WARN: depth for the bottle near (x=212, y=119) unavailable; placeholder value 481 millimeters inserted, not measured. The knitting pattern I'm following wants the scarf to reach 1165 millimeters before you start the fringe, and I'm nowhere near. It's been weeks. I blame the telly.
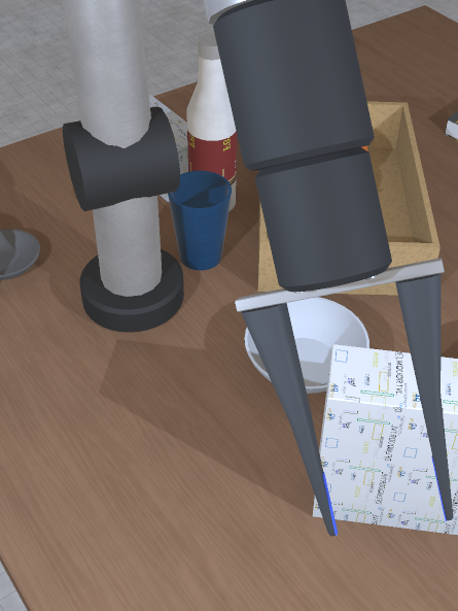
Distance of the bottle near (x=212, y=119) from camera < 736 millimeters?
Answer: no
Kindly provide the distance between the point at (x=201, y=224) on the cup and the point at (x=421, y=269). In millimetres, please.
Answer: 584 millimeters
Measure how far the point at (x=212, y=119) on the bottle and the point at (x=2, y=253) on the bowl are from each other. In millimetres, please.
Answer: 295 millimeters
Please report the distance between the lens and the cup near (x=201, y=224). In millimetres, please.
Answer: 964 millimeters
